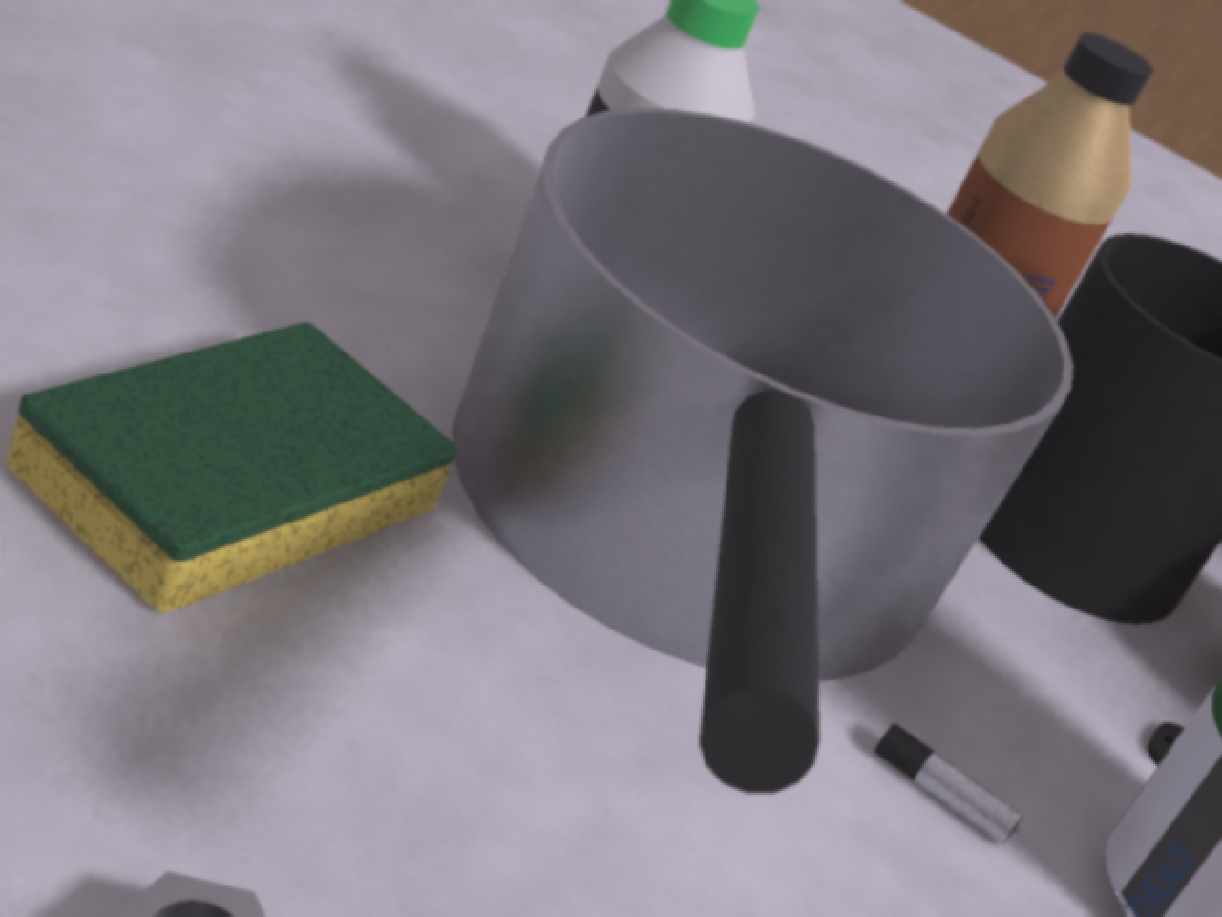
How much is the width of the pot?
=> Roughly 158 millimetres
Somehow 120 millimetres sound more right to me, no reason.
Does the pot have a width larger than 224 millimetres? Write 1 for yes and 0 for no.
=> 0
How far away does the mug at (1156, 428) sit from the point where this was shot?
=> Roughly 615 millimetres
